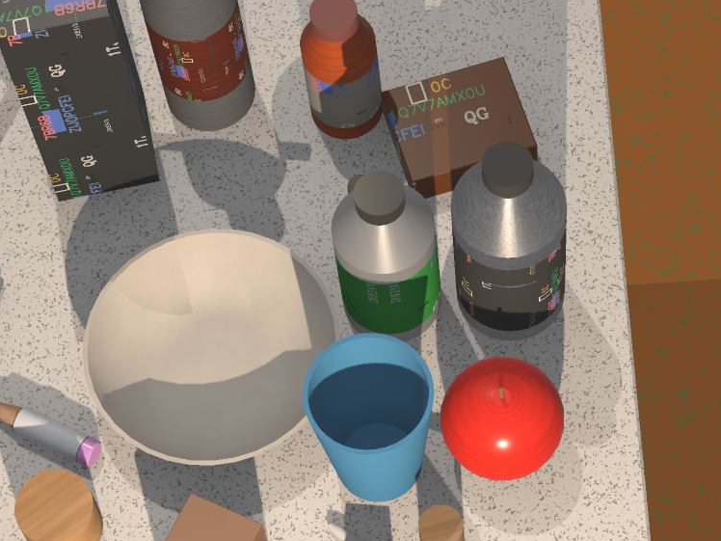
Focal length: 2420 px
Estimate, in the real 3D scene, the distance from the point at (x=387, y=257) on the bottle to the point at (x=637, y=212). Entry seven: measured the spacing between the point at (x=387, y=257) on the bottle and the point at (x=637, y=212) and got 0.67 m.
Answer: 0.67 m
